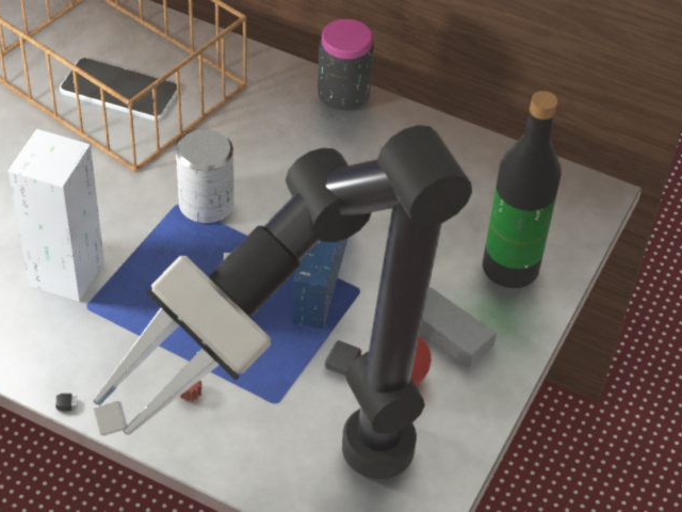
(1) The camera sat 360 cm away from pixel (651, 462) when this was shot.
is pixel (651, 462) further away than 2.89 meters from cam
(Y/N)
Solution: Y
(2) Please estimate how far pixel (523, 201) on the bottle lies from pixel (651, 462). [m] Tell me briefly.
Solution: Straight line: 1.29 meters.
